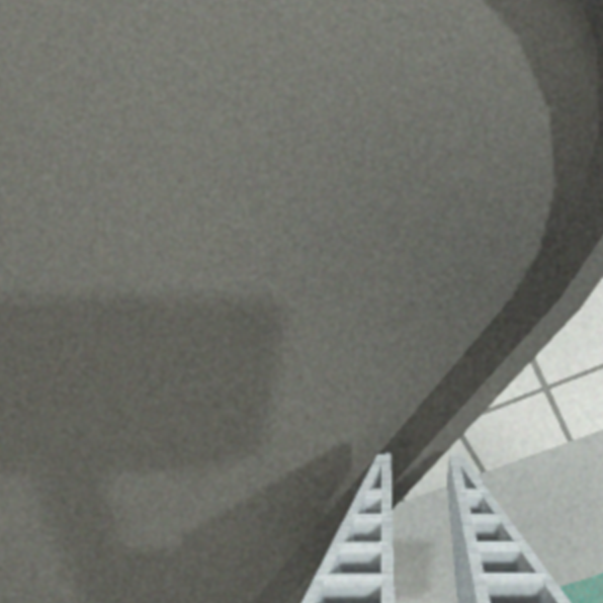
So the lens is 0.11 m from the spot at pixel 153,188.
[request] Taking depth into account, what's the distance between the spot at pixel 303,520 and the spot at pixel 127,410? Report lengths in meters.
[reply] 0.06
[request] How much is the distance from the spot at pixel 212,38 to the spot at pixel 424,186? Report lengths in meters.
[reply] 0.04
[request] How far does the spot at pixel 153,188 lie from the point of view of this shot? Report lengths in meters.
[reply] 0.11
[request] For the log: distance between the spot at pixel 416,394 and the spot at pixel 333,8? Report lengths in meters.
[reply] 0.08
